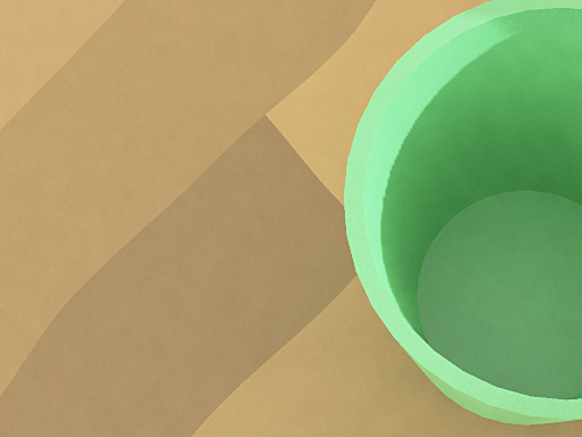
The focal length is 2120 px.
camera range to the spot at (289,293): 41.3 cm
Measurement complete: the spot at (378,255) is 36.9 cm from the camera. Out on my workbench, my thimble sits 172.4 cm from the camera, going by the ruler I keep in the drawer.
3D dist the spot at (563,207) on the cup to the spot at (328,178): 5 cm
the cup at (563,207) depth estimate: 44 cm
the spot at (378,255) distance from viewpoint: 36.9 cm
